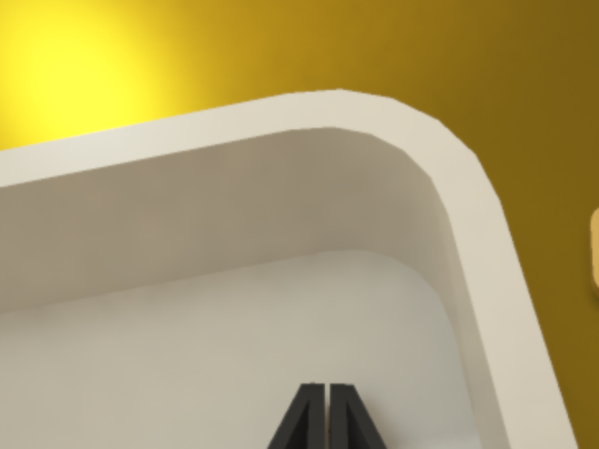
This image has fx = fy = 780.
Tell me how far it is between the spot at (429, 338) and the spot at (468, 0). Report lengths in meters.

0.087 meters

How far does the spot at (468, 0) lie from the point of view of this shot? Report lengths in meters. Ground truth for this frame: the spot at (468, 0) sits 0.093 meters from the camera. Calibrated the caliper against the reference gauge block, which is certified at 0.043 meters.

0.093 meters

